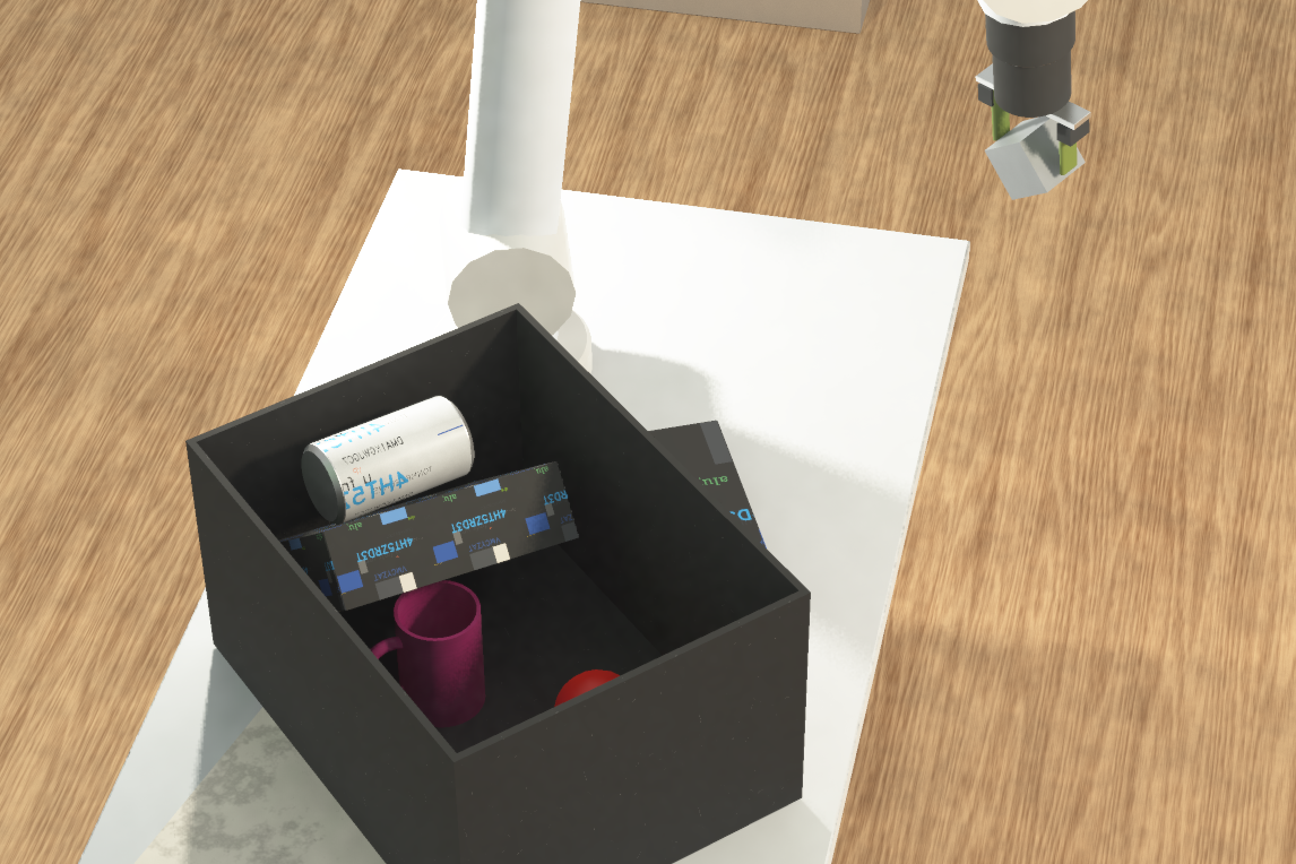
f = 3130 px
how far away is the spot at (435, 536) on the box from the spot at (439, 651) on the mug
0.09 m
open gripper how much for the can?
0.06 m
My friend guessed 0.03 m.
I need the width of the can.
0.06 m
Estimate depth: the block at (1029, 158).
2.66 m
